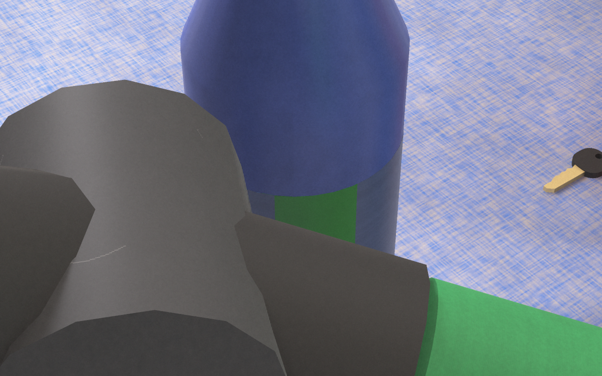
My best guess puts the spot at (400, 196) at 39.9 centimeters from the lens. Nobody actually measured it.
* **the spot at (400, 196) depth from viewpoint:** 60 centimeters.
